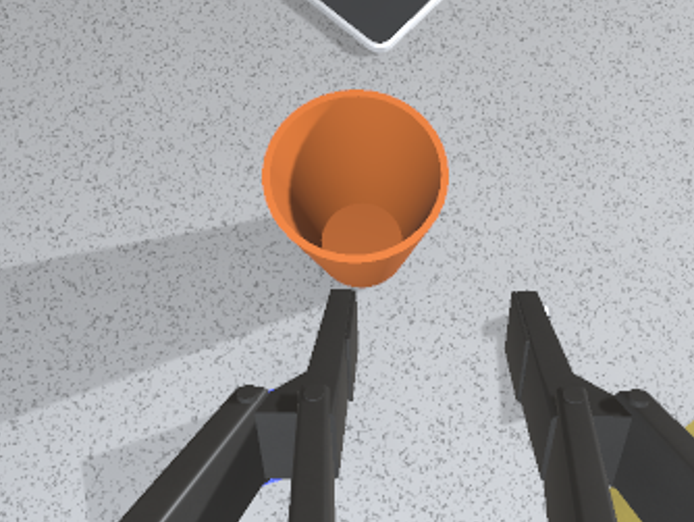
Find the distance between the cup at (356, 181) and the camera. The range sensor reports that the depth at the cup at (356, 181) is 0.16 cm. Roughly 29.3 cm. The 0.16 cm figure must have the wrong number or unit.
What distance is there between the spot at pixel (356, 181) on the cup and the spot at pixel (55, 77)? 19.6 cm
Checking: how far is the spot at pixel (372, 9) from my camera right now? 34.1 cm
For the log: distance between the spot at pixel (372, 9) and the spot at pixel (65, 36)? 18.5 cm
